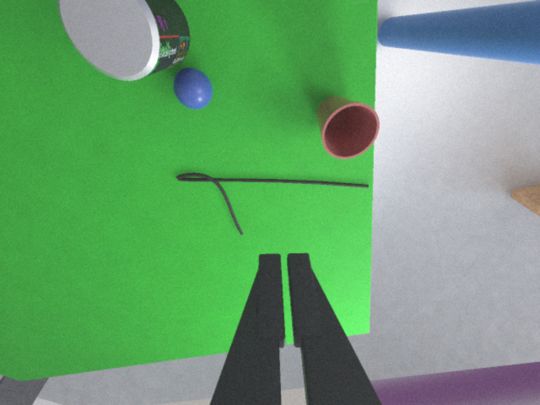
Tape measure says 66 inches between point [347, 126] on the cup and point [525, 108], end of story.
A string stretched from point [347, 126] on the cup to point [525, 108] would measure 66 inches.
